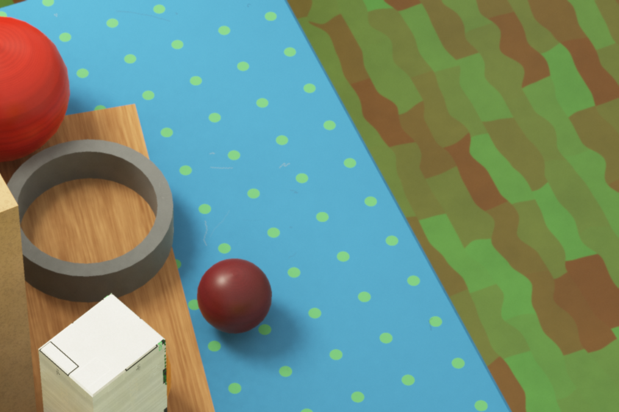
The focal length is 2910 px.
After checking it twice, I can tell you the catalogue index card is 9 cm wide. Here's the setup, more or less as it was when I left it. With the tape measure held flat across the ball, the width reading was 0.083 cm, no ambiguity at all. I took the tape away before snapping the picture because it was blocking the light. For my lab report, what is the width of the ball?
I think there's been a mix-up: it looks like 4 cm, not 0.083 cm.
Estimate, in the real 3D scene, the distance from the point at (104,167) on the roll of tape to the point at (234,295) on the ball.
13 cm
